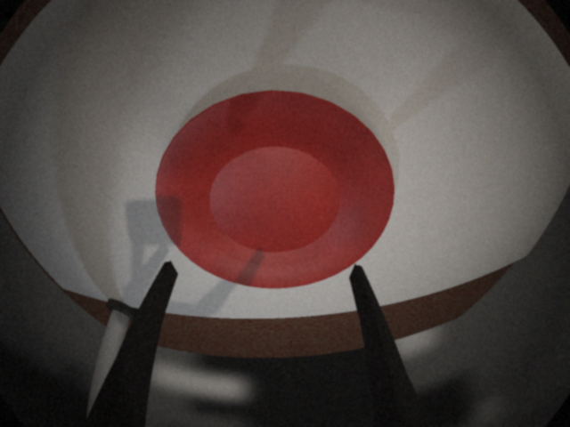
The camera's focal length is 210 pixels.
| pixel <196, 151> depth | 5.6 inches |
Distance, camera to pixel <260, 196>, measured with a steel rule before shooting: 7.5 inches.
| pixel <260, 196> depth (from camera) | 7.5 inches |
